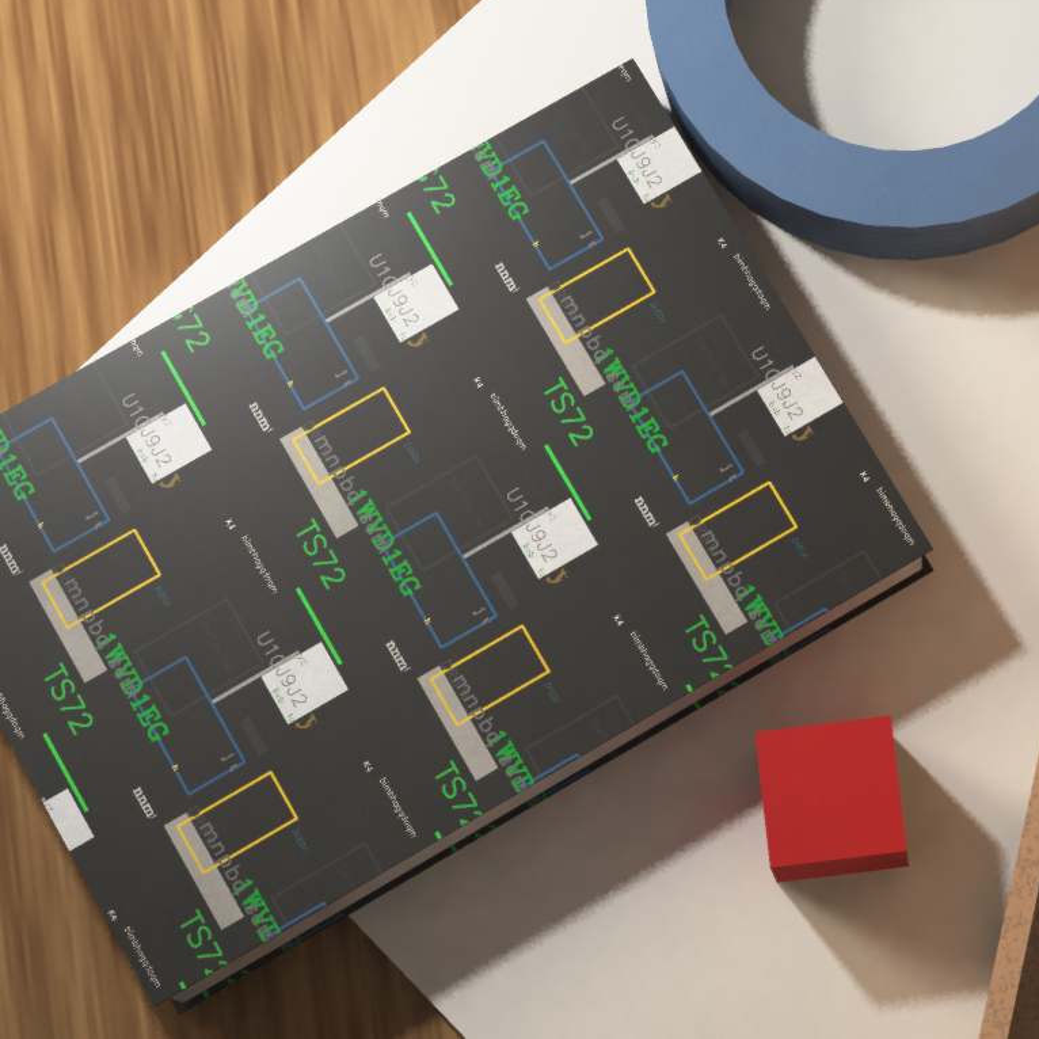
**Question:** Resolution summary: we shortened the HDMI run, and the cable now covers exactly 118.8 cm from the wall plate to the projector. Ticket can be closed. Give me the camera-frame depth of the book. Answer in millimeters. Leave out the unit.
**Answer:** 702

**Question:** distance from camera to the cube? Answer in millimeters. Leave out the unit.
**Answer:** 686

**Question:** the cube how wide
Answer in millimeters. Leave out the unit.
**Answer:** 27

